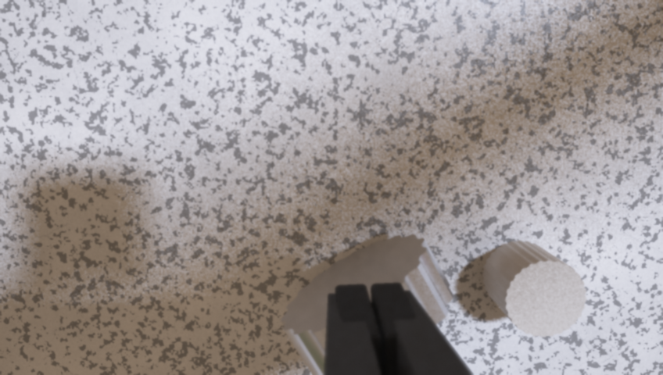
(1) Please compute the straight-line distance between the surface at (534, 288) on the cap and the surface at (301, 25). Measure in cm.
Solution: 10.8cm.
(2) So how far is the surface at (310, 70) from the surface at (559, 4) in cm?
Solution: 8.1cm.
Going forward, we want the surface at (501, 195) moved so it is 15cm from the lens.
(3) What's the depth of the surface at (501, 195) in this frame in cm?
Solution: 15.5cm.
